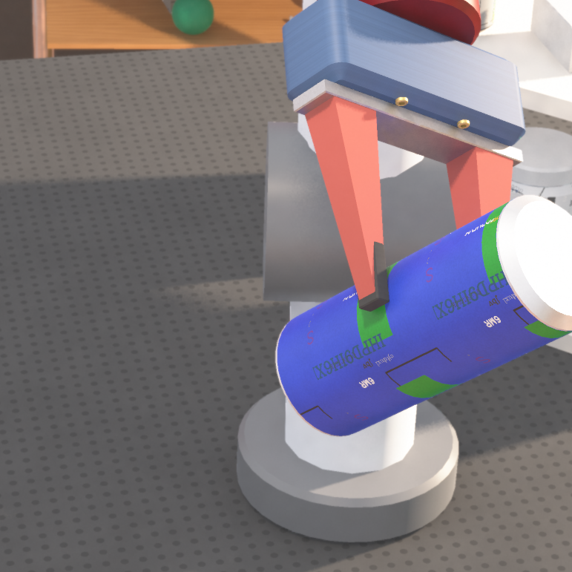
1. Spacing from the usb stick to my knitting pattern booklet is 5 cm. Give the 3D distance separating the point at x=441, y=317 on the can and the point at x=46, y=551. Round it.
55 cm
